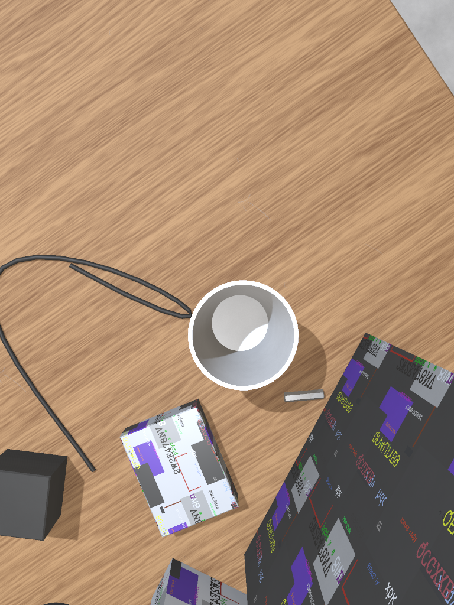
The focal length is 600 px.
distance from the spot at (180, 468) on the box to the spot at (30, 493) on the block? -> ~11.8 cm
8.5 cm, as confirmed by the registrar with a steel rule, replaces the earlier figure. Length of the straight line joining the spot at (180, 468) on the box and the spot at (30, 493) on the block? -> 8.5 cm
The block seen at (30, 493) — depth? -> ~33.8 cm
